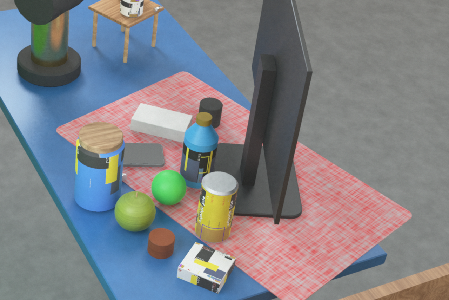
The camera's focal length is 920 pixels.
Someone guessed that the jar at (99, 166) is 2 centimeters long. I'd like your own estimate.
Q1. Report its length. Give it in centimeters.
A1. 17 centimeters

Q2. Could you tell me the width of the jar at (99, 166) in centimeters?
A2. 9 centimeters

